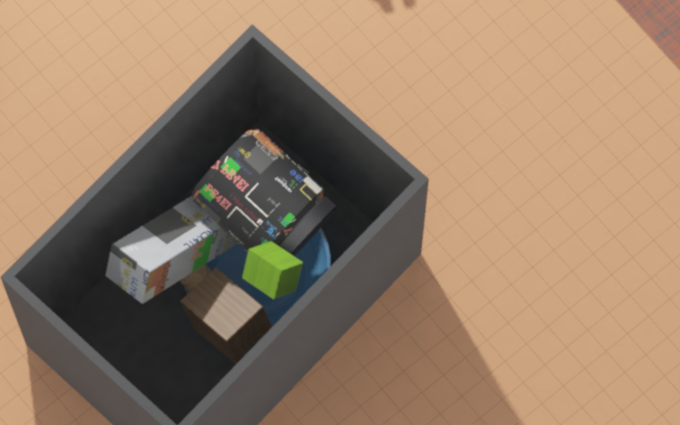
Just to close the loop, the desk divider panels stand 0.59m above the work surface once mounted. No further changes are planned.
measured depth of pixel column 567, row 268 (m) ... 2.71
